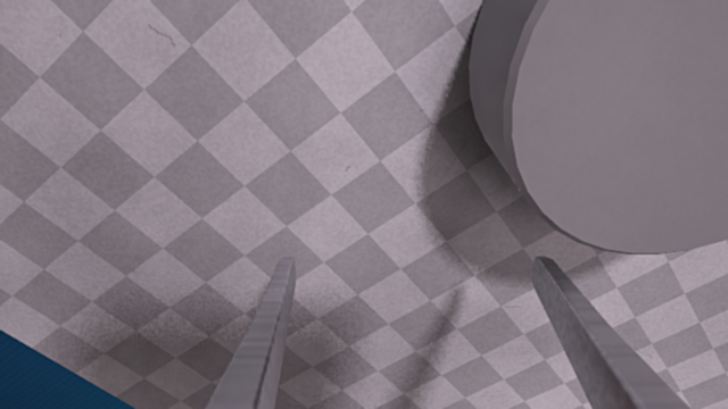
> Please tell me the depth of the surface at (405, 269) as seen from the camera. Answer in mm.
It's 105 mm away.
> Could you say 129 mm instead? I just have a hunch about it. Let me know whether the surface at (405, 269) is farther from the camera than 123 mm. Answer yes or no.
no
